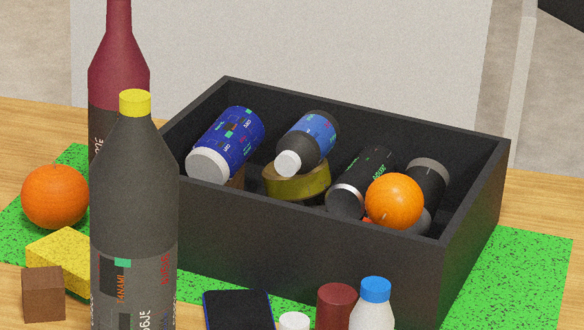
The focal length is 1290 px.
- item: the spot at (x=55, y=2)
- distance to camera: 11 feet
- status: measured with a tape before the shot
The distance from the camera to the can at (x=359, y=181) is 4 feet.
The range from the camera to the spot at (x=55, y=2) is 11 feet.
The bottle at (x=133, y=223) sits 3 feet from the camera.
